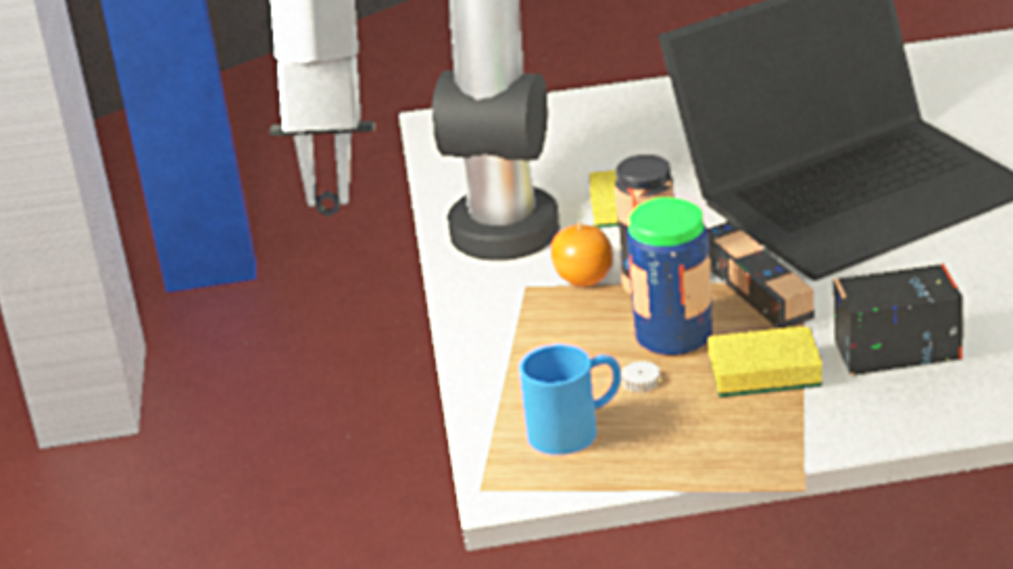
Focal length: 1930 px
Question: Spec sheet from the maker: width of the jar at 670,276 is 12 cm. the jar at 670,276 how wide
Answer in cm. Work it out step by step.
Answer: True span ≈ 12.0 cm (given)
No estimate is needed, so the answer is 12.0 cm.
